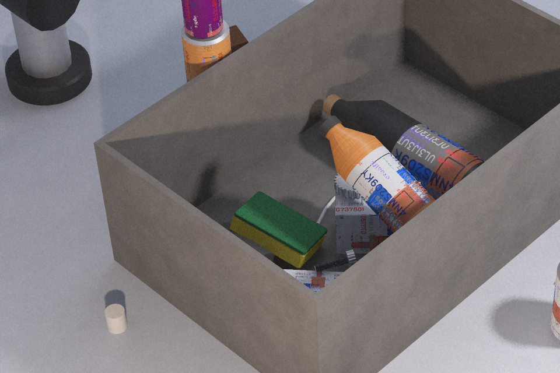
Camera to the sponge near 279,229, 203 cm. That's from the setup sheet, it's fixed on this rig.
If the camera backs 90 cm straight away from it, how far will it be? 293 cm
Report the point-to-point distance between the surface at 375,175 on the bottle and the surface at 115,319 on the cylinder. about 39 cm
